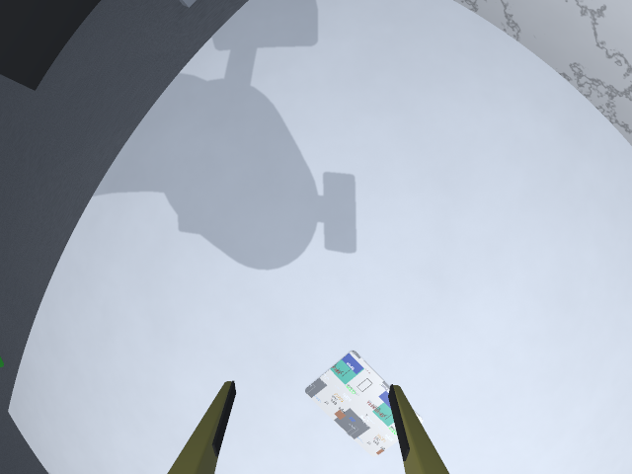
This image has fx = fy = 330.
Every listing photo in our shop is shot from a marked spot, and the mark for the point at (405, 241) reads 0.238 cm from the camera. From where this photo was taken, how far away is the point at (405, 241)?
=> Roughly 0.238m. The 0.238 cm figure must have the wrong number or unit.
